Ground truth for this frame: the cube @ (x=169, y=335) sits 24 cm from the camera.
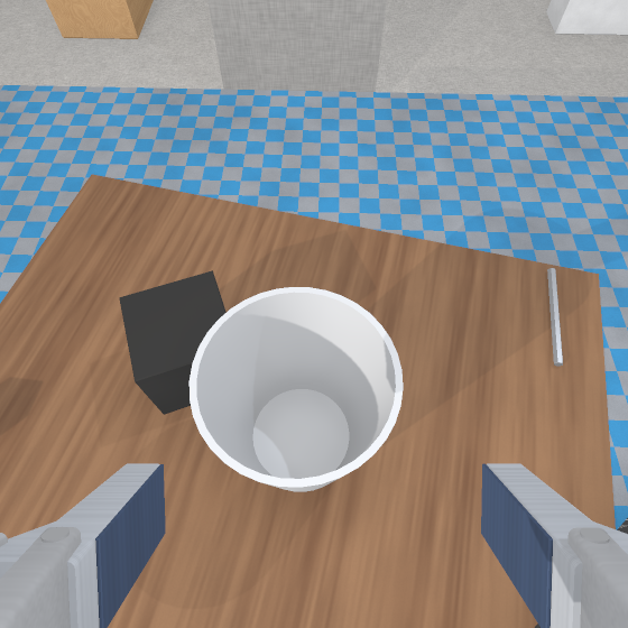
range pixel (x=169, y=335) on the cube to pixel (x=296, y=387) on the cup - 8 cm.
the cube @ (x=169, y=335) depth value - 24 cm.
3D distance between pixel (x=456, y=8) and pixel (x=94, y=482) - 221 cm.
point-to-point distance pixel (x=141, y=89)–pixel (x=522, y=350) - 40 cm.
